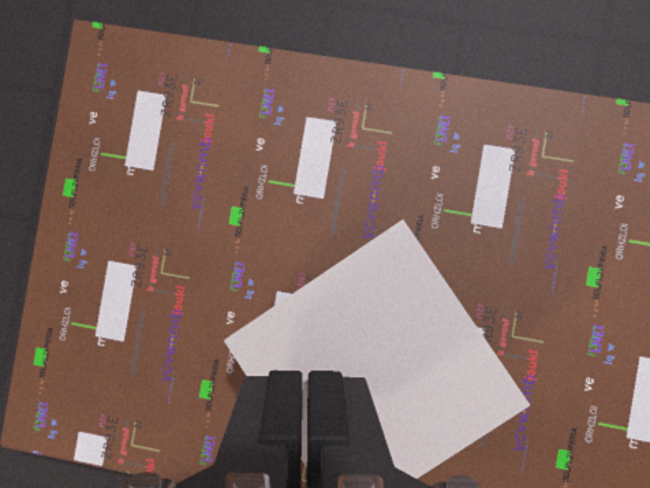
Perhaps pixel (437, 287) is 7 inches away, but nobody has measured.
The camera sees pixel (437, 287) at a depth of 6 inches.
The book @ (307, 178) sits 8 inches from the camera.
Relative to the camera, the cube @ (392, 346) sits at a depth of 6 inches.
